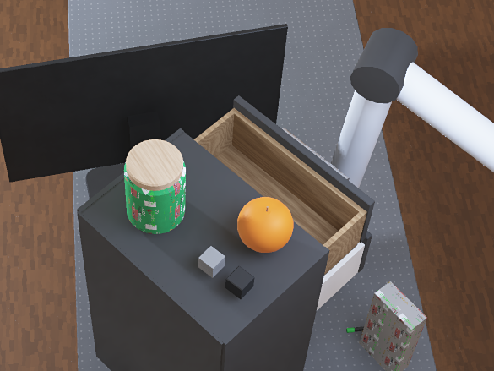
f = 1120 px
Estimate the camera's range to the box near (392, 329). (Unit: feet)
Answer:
6.3 feet.
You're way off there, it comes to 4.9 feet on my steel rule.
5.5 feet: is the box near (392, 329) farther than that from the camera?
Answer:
No.
